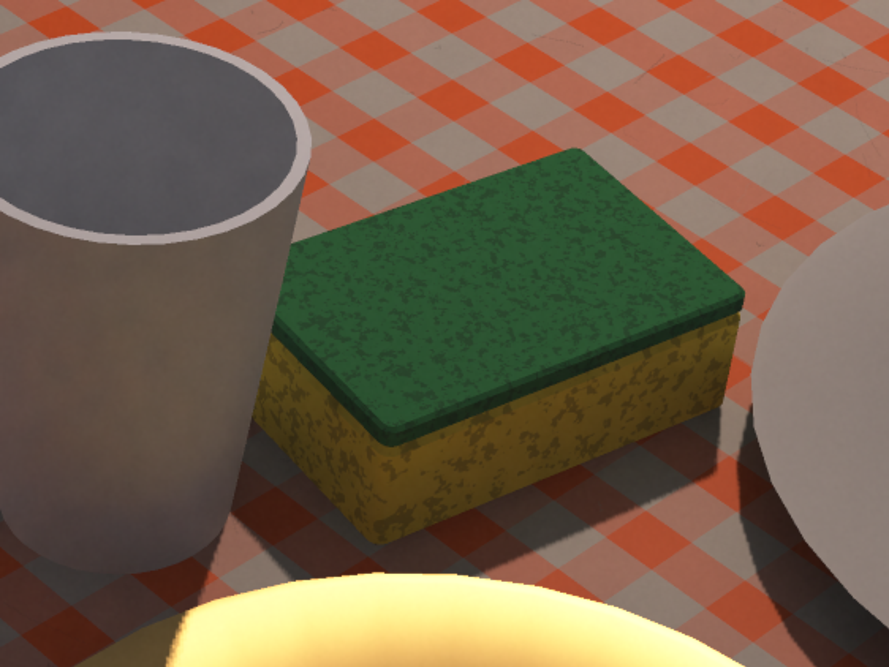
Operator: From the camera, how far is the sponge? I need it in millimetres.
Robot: Looks like 674 millimetres.
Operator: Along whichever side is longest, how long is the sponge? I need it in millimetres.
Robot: Probably 112 millimetres.
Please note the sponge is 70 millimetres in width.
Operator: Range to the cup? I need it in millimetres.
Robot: 558 millimetres.
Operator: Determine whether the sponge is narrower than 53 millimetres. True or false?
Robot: False.
